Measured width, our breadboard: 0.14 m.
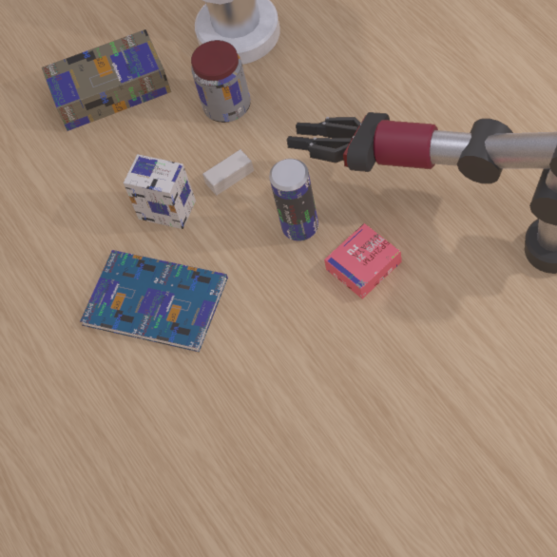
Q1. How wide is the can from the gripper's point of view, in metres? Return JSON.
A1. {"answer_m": 0.05}

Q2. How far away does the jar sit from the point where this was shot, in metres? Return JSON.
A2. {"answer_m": 1.74}

